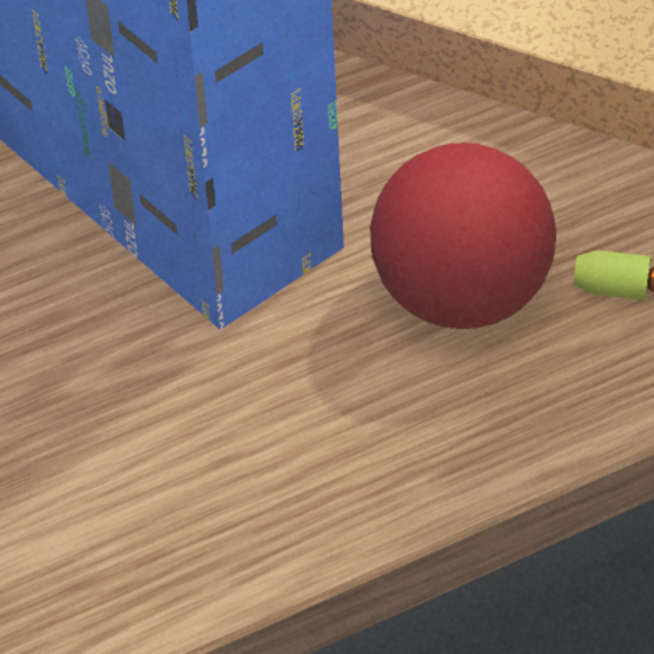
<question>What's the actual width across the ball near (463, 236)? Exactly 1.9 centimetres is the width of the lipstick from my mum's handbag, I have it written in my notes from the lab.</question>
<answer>around 6.3 centimetres</answer>
